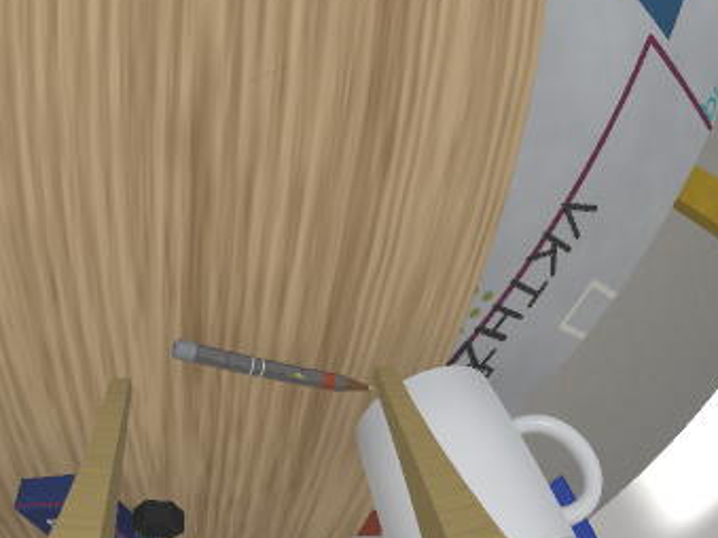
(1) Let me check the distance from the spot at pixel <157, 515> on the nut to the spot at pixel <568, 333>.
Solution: Around 236 millimeters.
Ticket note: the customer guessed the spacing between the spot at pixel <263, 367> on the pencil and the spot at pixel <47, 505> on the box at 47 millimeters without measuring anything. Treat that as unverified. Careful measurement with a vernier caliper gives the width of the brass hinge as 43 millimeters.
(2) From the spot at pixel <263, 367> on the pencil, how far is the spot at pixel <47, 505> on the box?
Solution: Roughly 142 millimeters.
